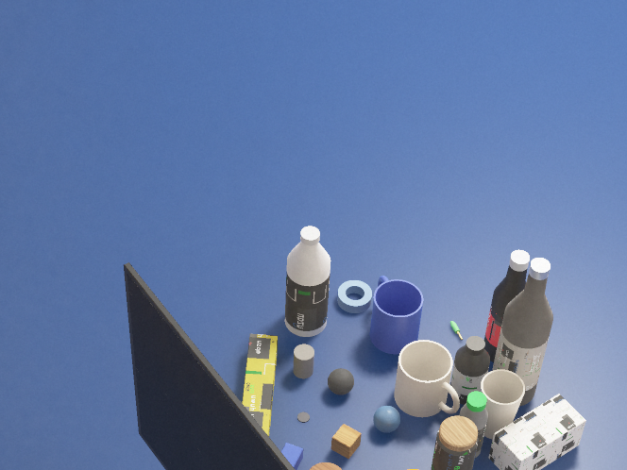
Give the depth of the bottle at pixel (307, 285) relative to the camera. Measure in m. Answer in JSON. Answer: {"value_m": 2.37}
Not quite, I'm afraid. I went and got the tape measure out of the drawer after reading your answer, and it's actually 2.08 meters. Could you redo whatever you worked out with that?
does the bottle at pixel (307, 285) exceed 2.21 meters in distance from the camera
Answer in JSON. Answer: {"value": false}
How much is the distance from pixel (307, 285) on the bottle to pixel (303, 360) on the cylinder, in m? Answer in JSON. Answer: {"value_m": 0.11}
